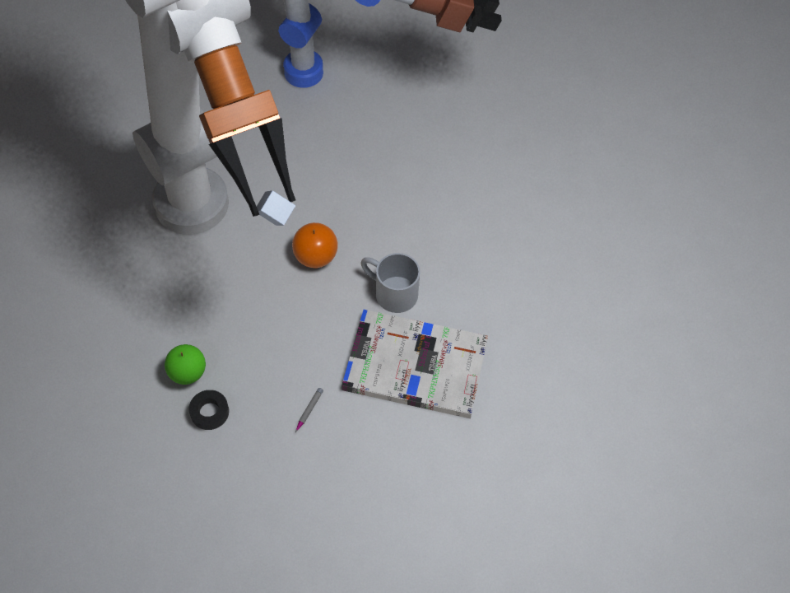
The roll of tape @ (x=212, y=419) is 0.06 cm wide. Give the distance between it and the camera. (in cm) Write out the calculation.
0.06 cm can't be right, so I'll go by the picture.
Real span ≈ 6.2 cm
Opposite edges: (190, 416), (227, 403)
Span in pixels = √((227 - 190)² + (416 - 403)²) = 39 px
Focal length ≈ 1060 px
Distance from the camera = focal length · real span / span in pixels = 1060 · 6.2 / 39 = 168.5 cm
